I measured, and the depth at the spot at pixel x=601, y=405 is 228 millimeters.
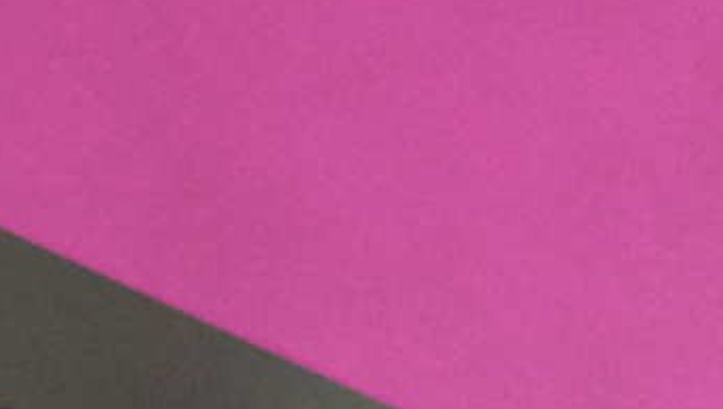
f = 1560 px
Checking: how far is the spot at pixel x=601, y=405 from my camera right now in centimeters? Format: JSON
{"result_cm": 22.8}
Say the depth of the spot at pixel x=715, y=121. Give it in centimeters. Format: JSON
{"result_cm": 21.6}
